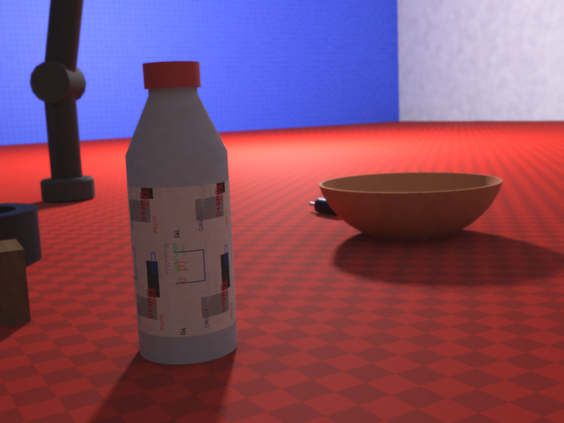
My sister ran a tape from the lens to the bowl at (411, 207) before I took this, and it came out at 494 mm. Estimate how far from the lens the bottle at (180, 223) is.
286 mm.
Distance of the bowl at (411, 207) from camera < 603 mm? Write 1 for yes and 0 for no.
1
